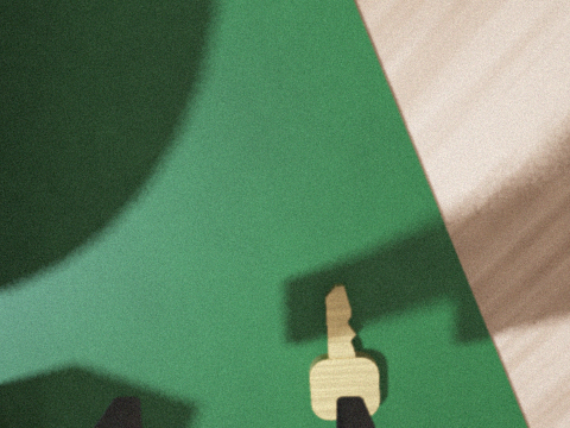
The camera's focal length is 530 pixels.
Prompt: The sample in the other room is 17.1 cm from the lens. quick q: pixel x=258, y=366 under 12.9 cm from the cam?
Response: No.

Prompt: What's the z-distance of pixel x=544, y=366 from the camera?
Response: 15.4 cm from the camera.

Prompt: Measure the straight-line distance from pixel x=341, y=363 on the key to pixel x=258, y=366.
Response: It comes to 2.4 cm.

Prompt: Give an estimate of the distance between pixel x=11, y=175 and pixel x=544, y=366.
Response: About 15.8 cm apart.

